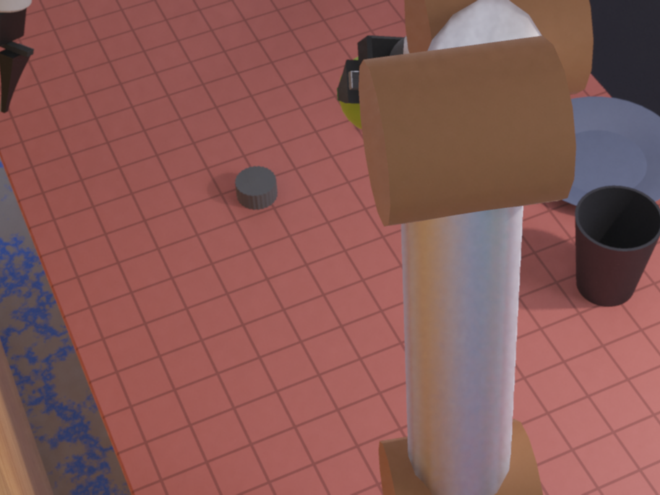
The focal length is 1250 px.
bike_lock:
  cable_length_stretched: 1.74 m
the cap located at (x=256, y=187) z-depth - 1.37 m.
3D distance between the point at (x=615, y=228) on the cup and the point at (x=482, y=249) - 0.56 m.
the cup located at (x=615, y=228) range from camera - 1.28 m.
